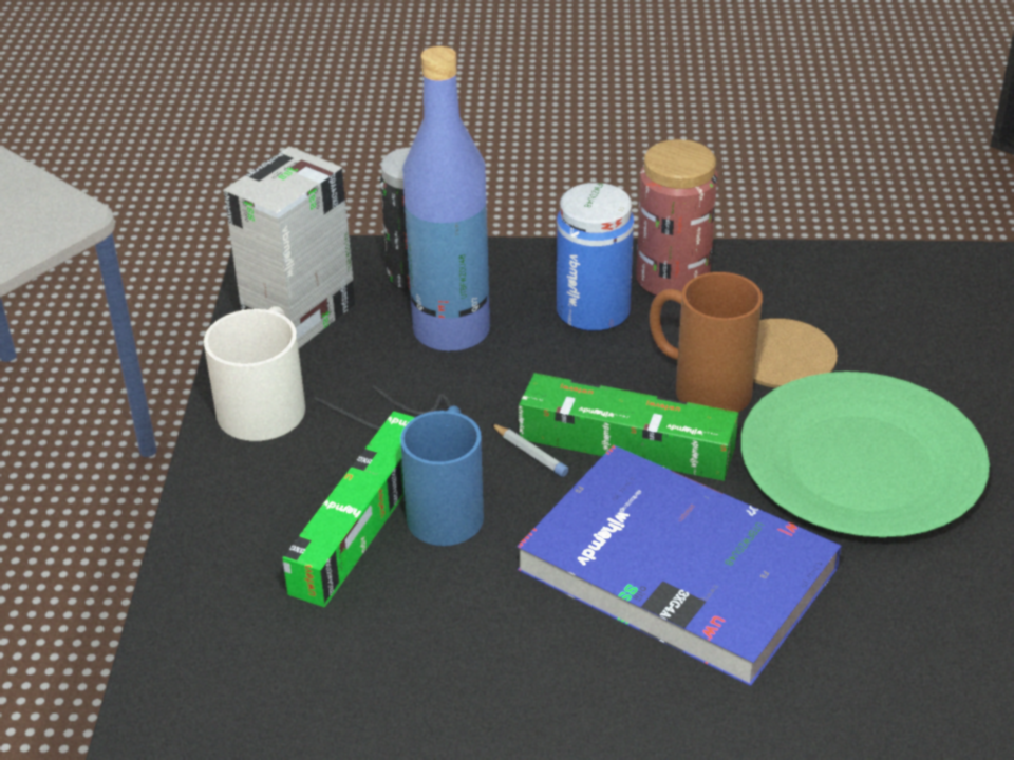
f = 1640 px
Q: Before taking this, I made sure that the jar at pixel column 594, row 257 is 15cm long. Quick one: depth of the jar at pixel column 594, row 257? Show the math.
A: Physical size: about 15.0 cm (as stated)
Opposite edges: (595, 183), (595, 330)
Apparent size = 330 - 183 = 147 px
Distance = focal length * physical size / apparent size = 1640 * 15.0 / 147 = 167.3 cm
